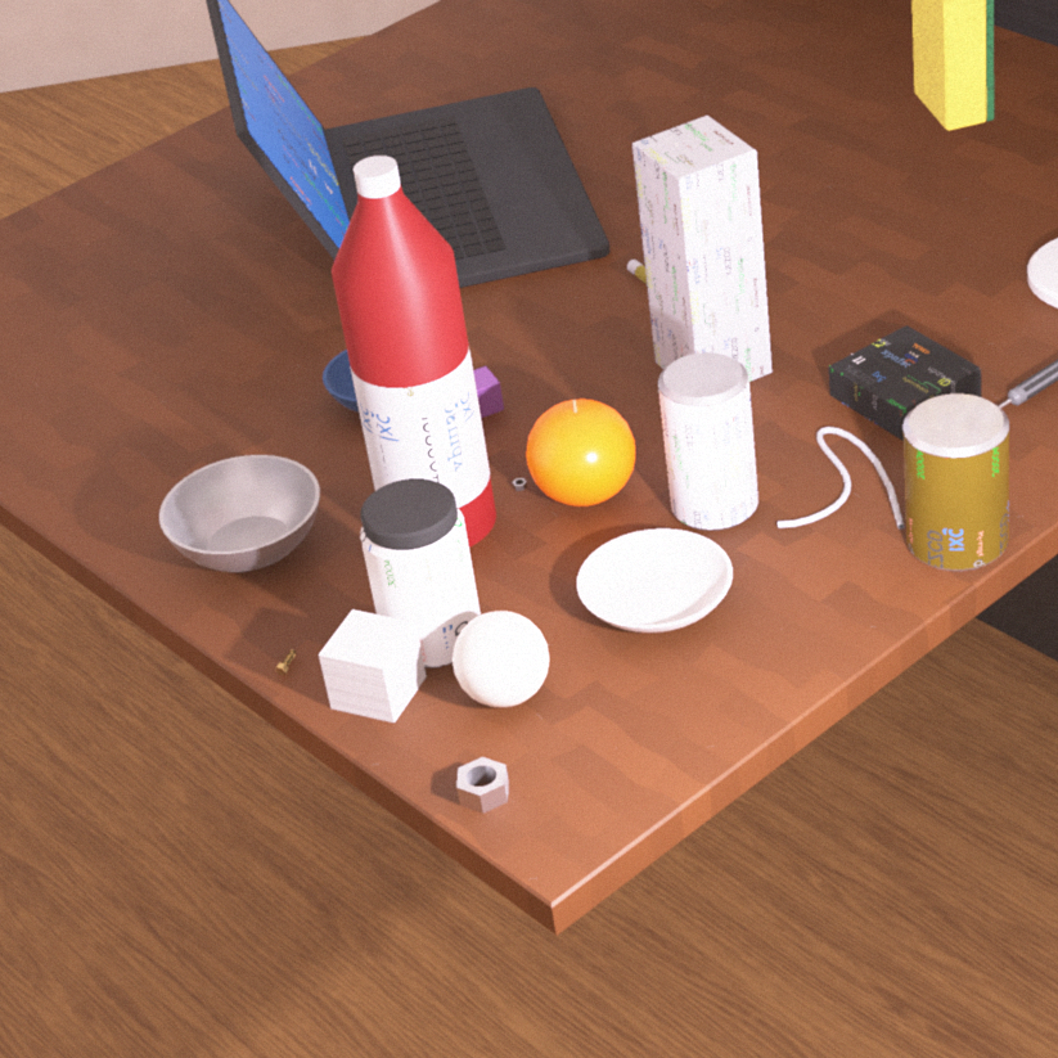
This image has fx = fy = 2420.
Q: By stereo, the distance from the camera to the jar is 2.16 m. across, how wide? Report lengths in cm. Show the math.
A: Distance from the camera ≈ 216.0 cm (as stated)
Edges: (371, 581), (471, 564)
Size in pixels = √((471 − 371)² + (581 − 564)²) = 101 px
Actual size = distance from the camera × size in pixels ÷ focal length = 216.0 × 101 ÷ 2420 = 9.0 cm
